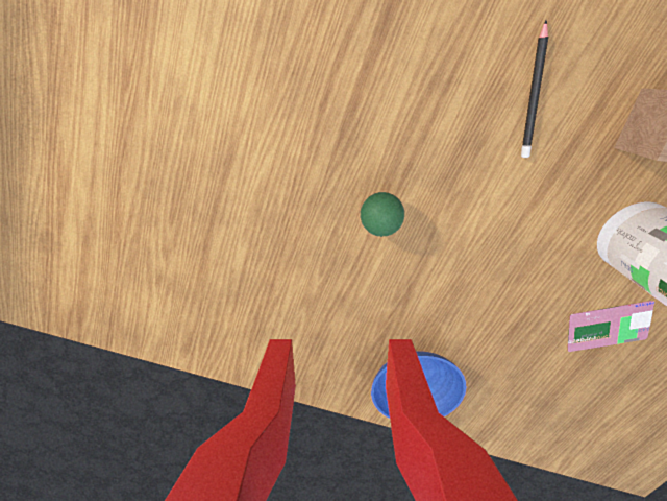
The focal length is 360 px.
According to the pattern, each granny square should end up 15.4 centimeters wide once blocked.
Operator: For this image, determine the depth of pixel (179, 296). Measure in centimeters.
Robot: Roughly 39.1 centimeters from the viewpoint.
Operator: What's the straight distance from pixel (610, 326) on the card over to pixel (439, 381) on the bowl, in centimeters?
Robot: roughly 19.7 centimeters
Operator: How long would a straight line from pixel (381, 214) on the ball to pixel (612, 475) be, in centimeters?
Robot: Somewhere around 55 centimeters.
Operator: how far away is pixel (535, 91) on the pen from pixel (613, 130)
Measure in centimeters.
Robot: Close to 8.4 centimeters.
